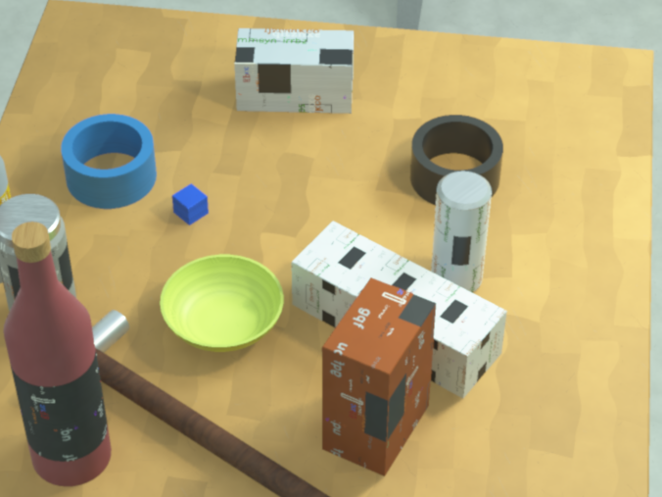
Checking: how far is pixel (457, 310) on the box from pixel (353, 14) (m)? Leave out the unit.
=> 1.95
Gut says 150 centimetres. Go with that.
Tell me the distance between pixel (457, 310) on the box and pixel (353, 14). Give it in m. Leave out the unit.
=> 1.95
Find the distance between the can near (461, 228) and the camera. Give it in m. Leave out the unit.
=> 1.63
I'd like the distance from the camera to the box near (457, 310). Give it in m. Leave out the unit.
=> 1.6
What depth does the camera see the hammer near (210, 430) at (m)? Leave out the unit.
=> 1.55
